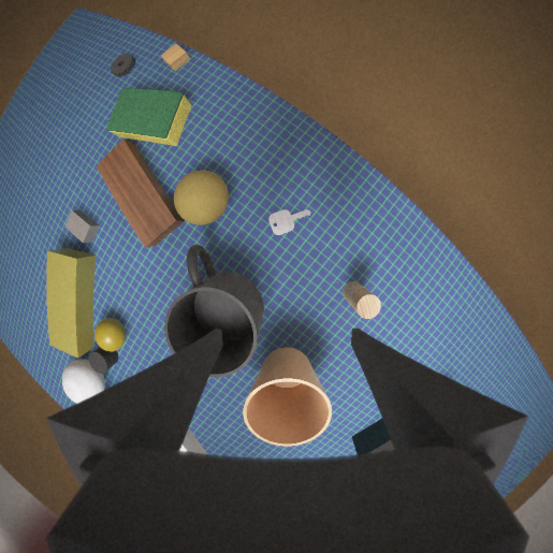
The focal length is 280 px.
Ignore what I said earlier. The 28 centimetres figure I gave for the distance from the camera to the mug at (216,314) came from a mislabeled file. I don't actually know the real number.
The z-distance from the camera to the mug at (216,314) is 31.7 centimetres.
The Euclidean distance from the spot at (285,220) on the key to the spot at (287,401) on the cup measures 20.8 centimetres.
